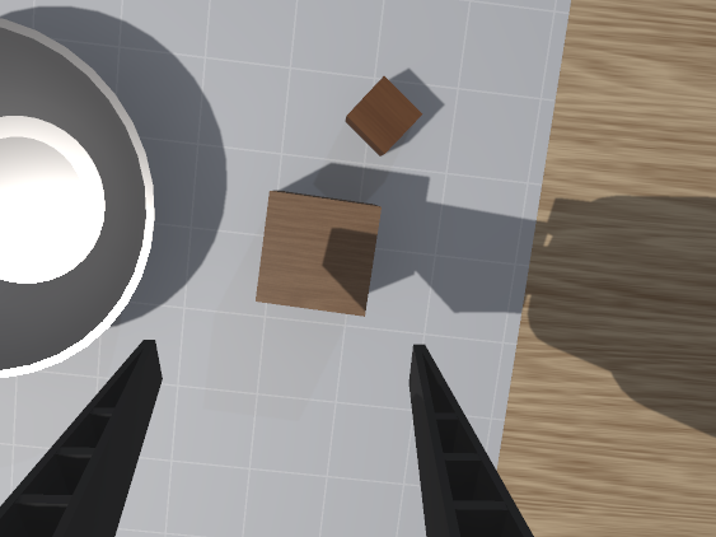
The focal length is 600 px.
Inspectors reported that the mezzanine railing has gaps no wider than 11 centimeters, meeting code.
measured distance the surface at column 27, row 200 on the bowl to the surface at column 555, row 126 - 22 centimeters.
